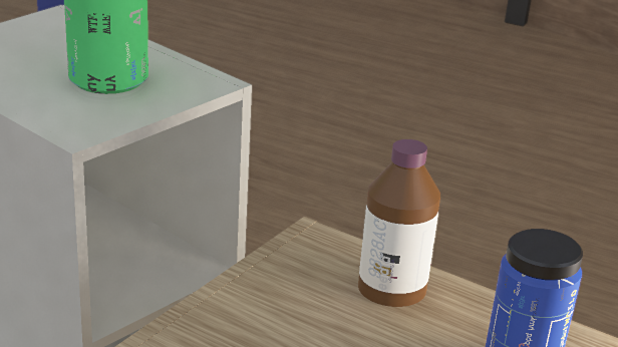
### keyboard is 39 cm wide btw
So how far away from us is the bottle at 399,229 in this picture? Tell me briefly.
It's 104.5 cm away.

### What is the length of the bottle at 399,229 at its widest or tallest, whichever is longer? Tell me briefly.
Maybe 15.4 cm.

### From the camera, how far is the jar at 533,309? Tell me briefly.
93.6 cm or so.

